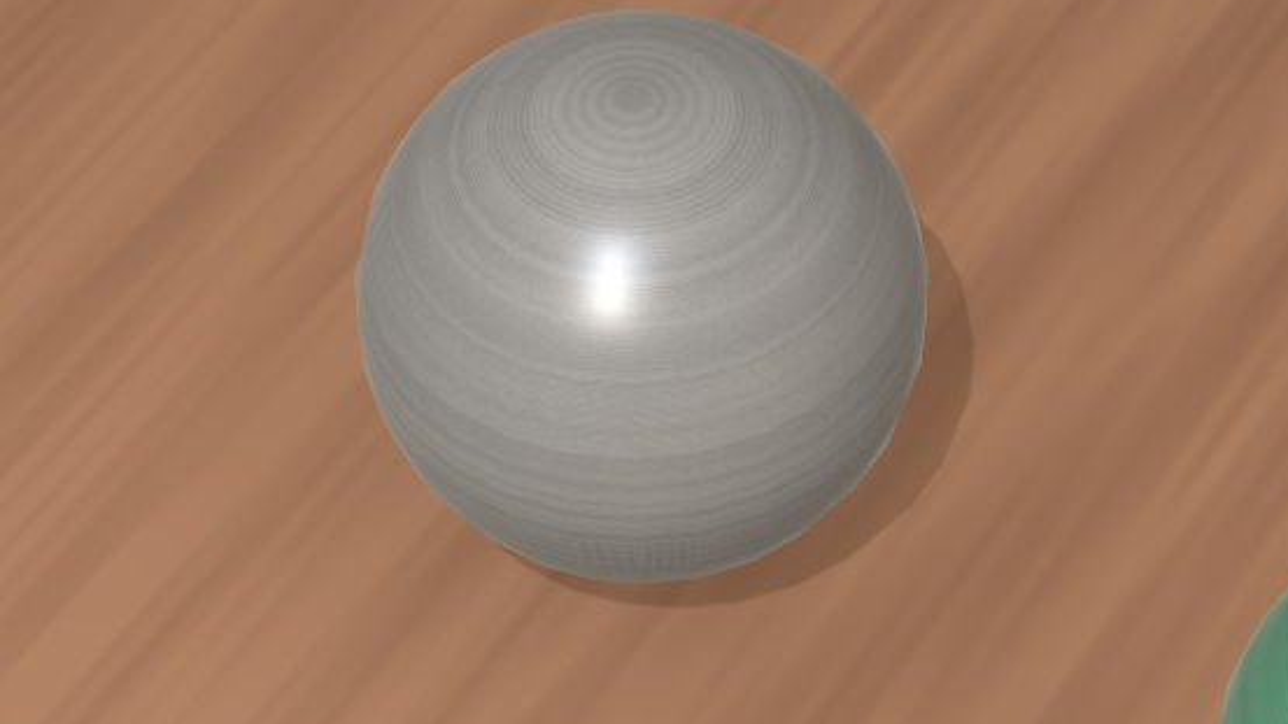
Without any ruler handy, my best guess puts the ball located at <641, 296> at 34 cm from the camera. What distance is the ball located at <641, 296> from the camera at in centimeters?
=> 41.6
